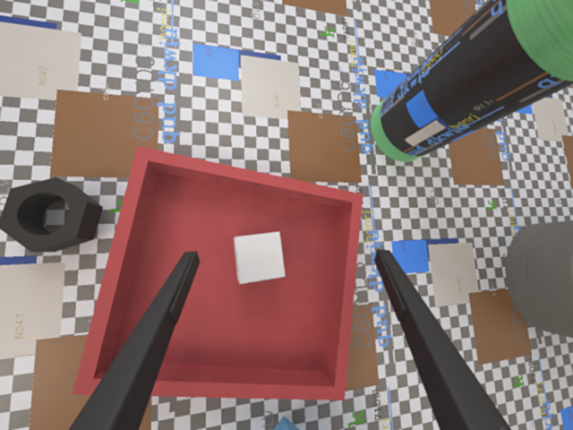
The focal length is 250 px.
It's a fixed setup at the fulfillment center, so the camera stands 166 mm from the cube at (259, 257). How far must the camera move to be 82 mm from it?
84 mm
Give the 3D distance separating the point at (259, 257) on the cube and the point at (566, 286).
260 mm
